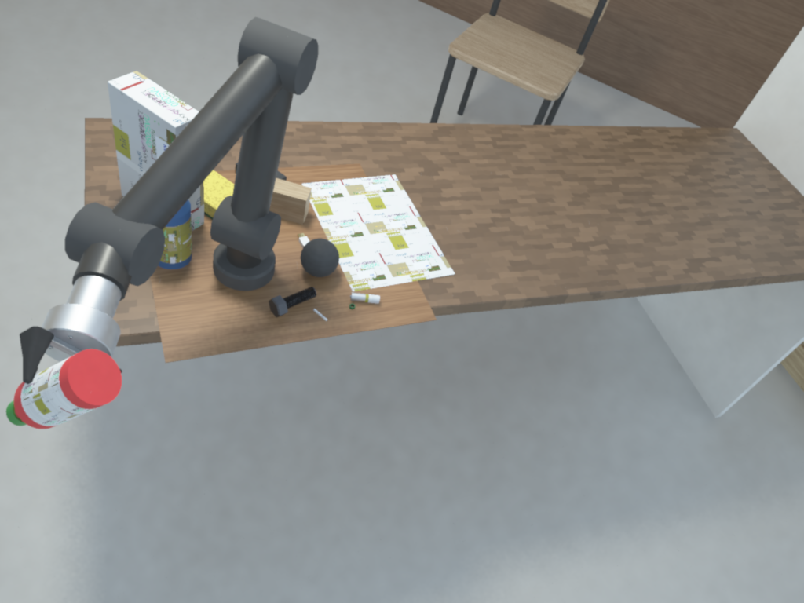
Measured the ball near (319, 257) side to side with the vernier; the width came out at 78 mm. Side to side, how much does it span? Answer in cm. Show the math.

Actual span ≈ 7.8 cm (as stated)
Answer: 7.8 cm
